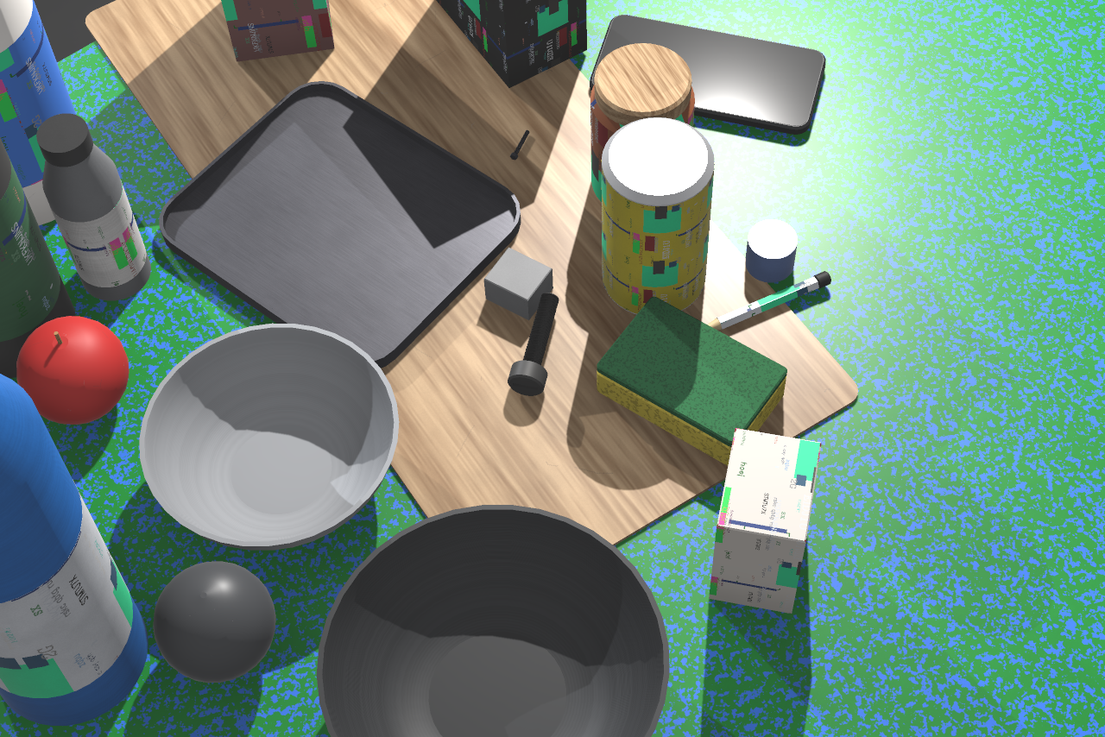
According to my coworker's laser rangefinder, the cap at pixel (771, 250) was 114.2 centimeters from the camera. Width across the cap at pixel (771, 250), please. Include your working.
Depth = 114.2 cm (your figure)
Edges: (747, 247), (795, 254)
Span in pixels = √((795 − 747)² + (254 − 247)²) = 49 px
Focal length ≈ 1820 px
Physical span = depth × span in pixels ÷ focal length = 114.2 × 49 ÷ 1820 = 3.1 cm
